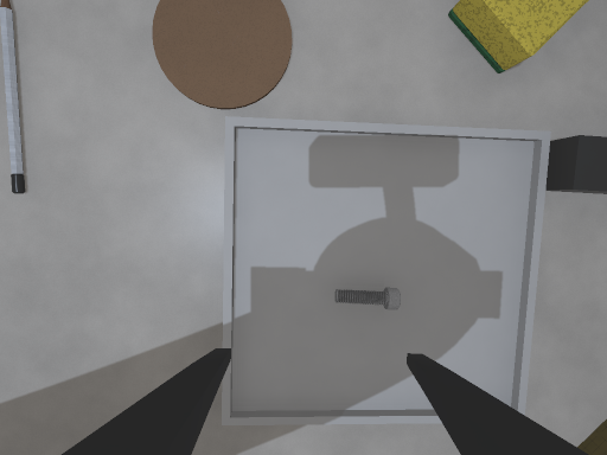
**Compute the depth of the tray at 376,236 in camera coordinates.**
255mm

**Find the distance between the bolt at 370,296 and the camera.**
248mm

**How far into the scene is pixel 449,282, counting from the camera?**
262mm

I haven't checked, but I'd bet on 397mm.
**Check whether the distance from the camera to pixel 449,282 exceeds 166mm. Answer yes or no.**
Yes

